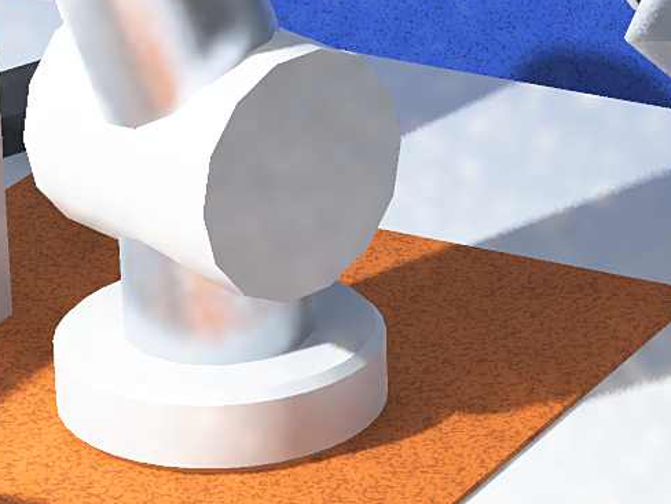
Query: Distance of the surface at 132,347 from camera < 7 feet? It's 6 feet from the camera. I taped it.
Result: yes
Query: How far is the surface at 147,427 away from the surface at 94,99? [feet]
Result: about 0.4 feet
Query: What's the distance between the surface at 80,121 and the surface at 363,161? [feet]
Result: about 0.4 feet
